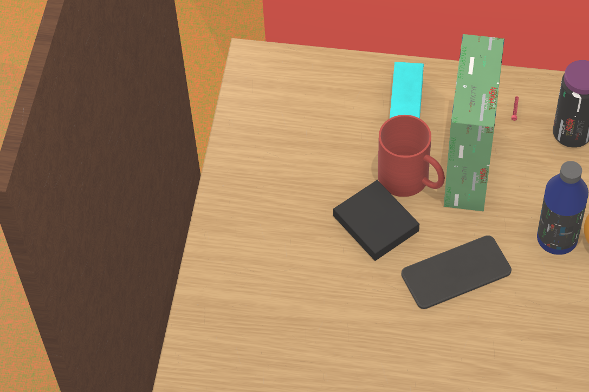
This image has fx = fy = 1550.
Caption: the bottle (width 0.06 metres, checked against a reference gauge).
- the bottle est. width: 0.06 metres
